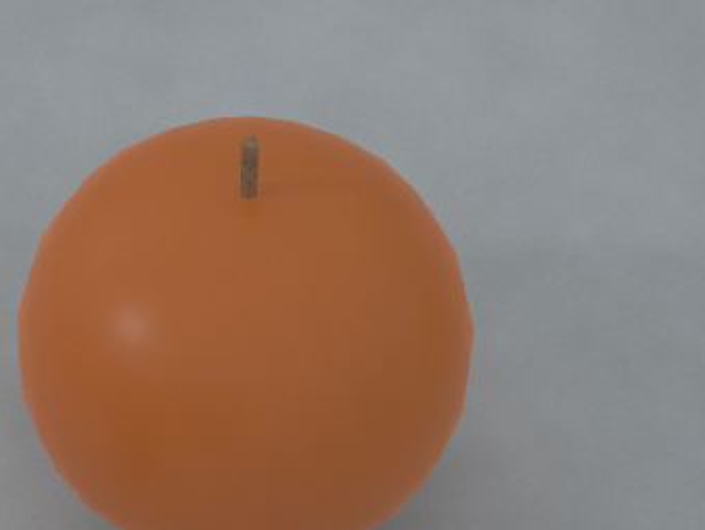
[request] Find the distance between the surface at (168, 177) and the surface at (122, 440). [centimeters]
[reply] 4 cm.
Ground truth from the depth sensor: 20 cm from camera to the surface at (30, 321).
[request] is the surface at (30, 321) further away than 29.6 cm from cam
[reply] No.
